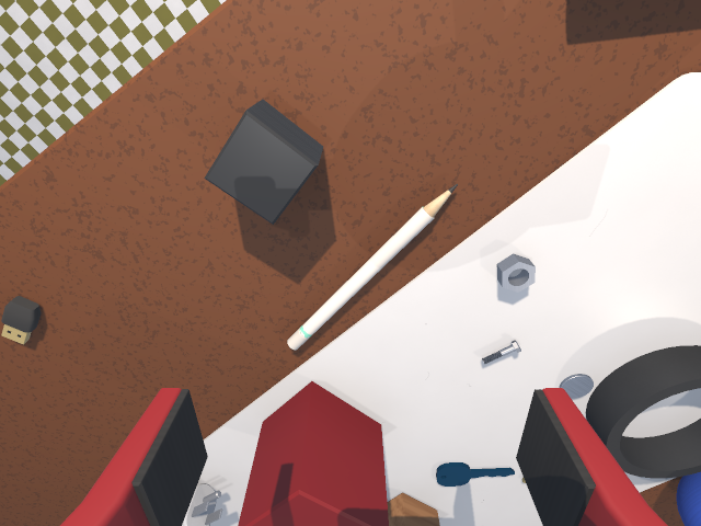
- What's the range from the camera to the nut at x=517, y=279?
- 0.2 metres.
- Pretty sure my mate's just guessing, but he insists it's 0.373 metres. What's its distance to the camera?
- 0.2 metres.
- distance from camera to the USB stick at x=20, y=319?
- 0.212 metres.
